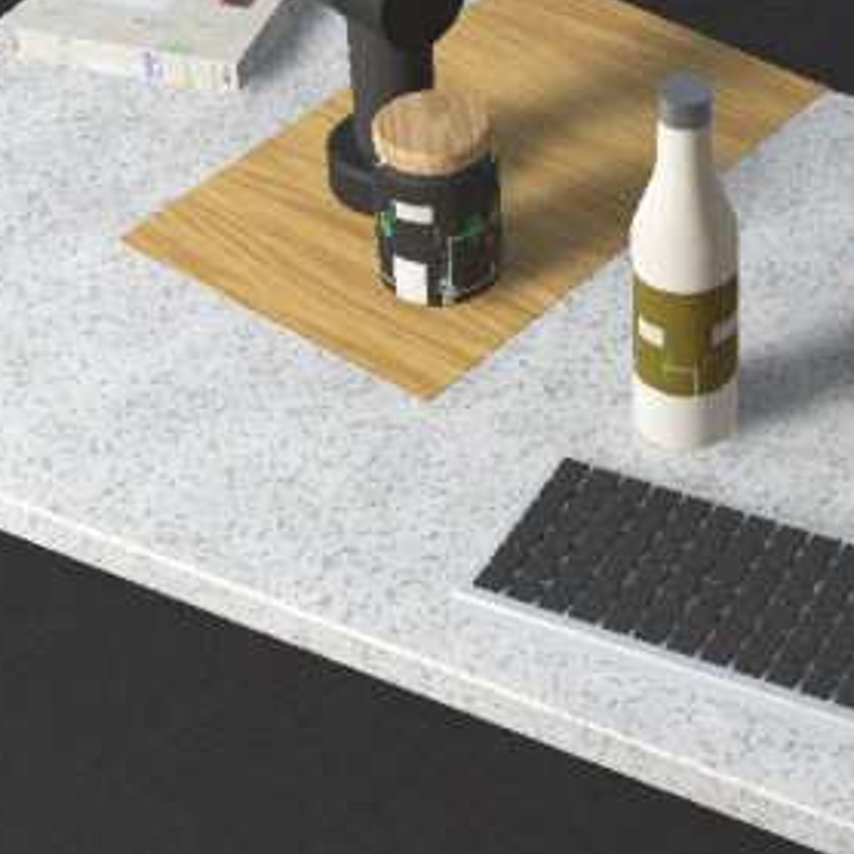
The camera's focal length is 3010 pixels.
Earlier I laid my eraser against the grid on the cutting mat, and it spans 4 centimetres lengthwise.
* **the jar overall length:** 13 centimetres.
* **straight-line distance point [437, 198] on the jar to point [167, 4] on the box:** 38 centimetres.
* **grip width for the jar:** 7 centimetres.
